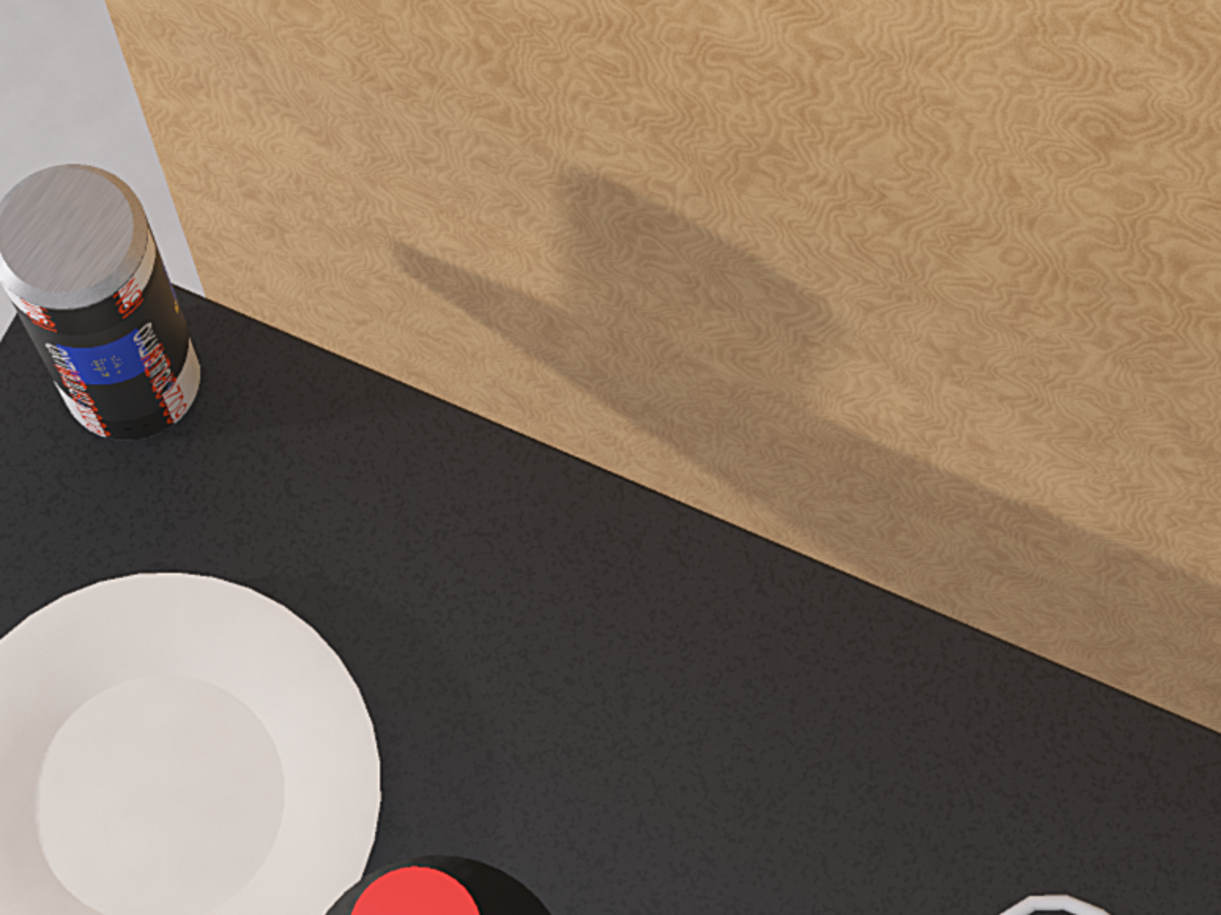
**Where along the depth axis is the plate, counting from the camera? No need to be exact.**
83 cm

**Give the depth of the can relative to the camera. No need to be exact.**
76 cm

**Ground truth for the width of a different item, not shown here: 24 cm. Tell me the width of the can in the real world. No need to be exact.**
5 cm

